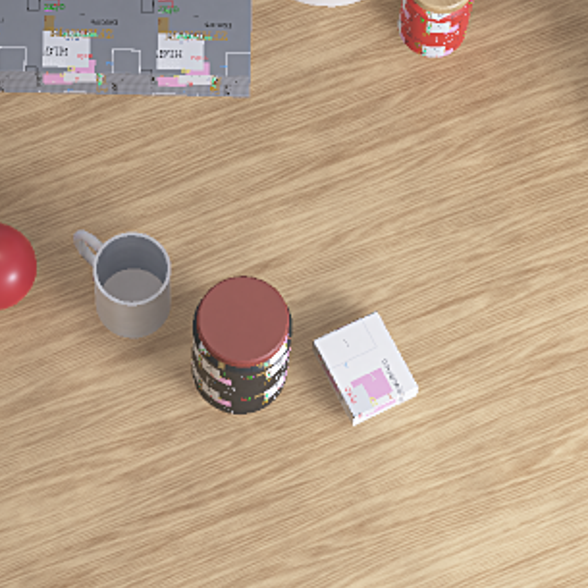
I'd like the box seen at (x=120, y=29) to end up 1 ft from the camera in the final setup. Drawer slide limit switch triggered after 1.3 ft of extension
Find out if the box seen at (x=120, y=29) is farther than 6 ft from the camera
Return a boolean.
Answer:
true
